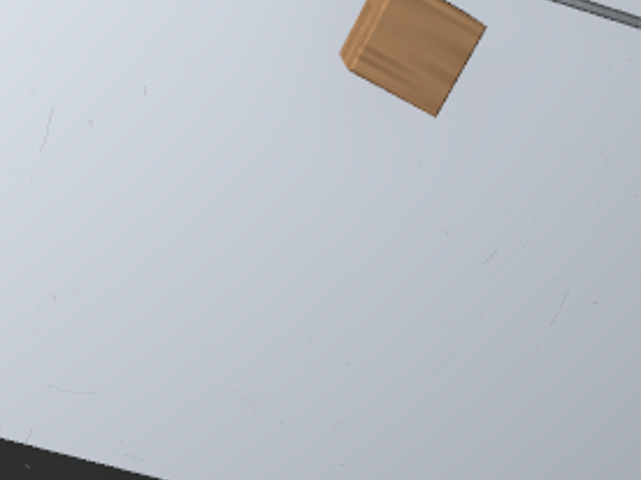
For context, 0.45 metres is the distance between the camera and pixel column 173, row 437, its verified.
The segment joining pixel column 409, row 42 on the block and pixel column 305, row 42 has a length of 0.051 metres.
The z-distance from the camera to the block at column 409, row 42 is 0.359 metres.
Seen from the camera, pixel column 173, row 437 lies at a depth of 0.45 metres.
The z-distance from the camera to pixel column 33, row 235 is 0.413 metres.
